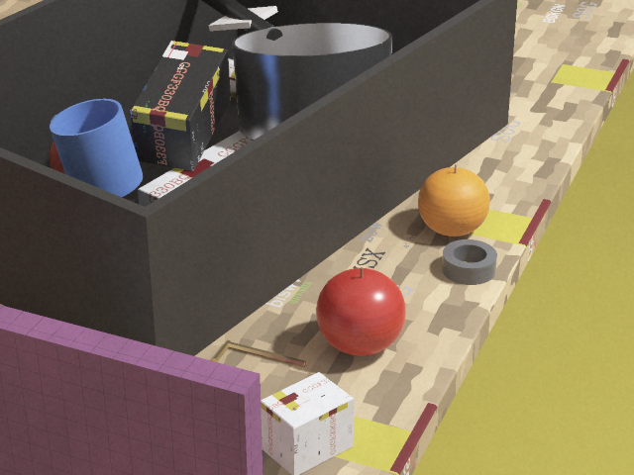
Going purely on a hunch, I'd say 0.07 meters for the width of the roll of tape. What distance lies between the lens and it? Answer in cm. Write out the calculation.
Real size: about 5.1 cm
Endpoints: (443, 262), (496, 262)
Apparent size = 496 - 443 = 53 px
Focal length: about 1430 px
Depth = focal length * real size / apparent size = 1430 * 5.1 / 53 = 137.6 cm
